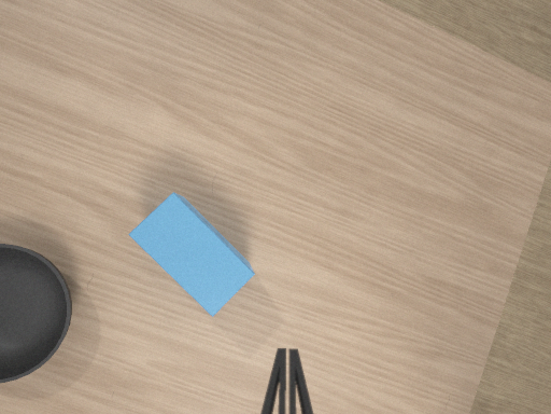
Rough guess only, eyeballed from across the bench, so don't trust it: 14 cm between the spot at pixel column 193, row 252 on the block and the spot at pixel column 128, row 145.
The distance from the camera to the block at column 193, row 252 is 28.7 cm.
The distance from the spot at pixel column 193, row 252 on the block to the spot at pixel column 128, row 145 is 14.2 cm.
